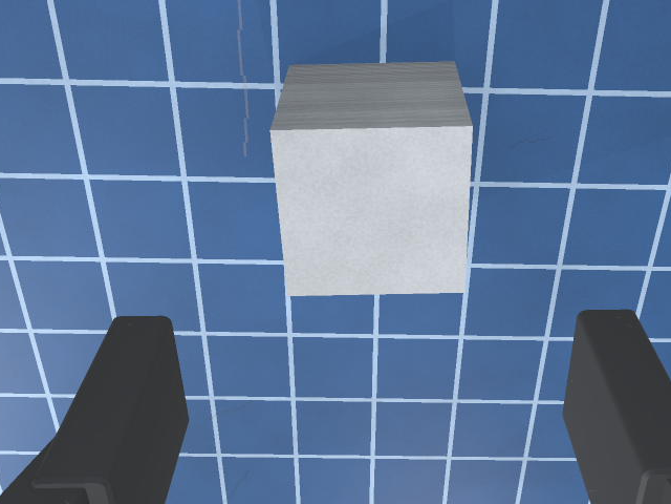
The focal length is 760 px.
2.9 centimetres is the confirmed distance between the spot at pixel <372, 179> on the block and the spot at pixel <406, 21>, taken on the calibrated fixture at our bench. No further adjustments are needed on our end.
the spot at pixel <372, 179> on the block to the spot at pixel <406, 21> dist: 2.9 centimetres
